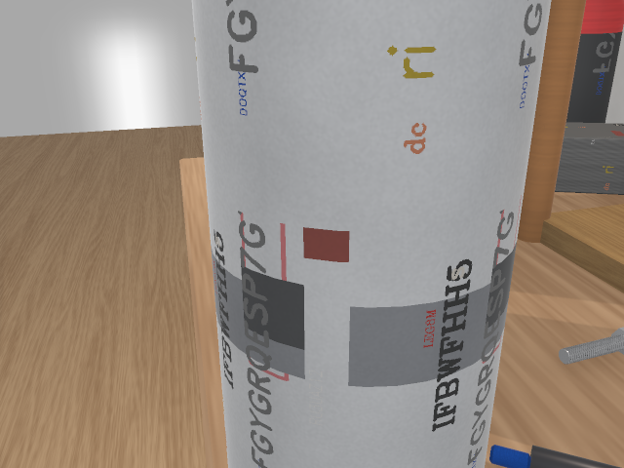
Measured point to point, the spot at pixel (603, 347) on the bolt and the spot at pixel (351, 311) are 16 cm apart.
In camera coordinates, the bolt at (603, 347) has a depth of 22 cm.
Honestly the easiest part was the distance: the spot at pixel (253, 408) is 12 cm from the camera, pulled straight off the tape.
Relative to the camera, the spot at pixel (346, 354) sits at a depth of 10 cm.
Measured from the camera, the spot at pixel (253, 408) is 12 cm away.
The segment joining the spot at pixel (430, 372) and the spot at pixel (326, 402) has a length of 2 cm.
